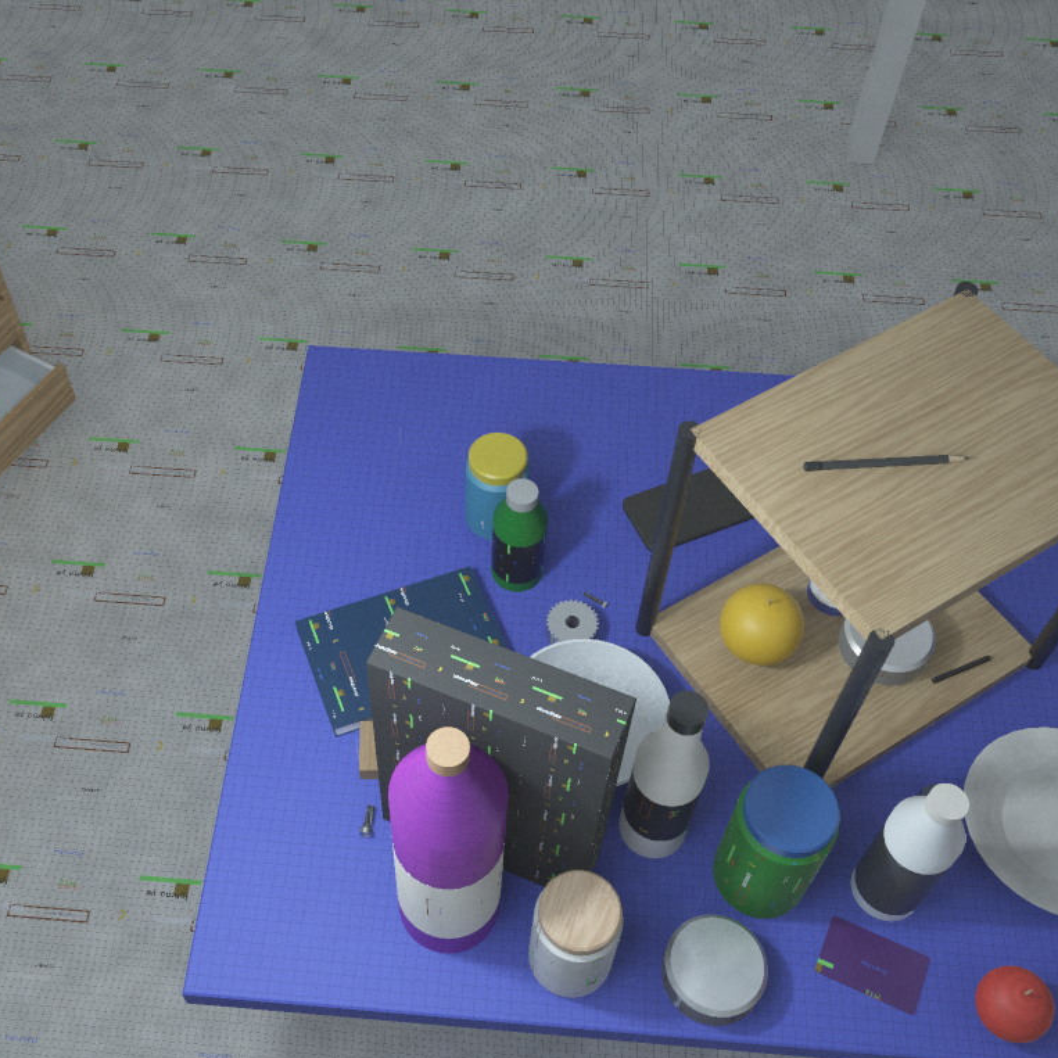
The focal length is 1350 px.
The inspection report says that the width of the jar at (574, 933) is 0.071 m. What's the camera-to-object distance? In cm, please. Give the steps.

True size = 7.1 cm (given)
Edge pixels: (533, 927), (618, 939)
Size in pixels = sqrt((618 - 533)^2 + (939 - 927)^2) = 86 px
Distance = focal length * true size / size in pixels = 1350 * 7.1 / 86 = 111.5 cm
